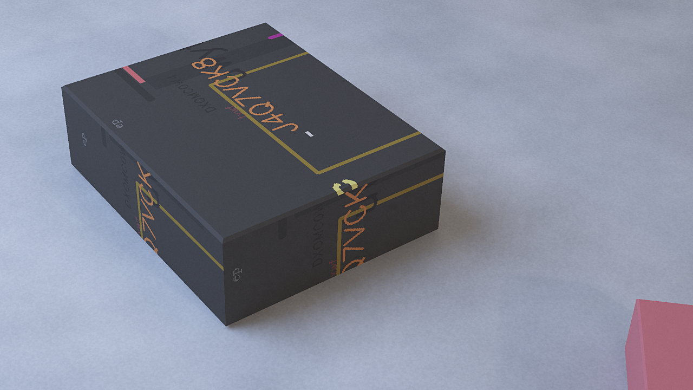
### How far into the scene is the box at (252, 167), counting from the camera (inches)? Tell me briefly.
Close to 11.4 in.

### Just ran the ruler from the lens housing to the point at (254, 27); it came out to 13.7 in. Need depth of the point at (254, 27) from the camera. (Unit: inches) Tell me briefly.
Depth: 13.7 in.

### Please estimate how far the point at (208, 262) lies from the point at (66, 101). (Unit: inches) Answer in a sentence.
I get 2.9 in.

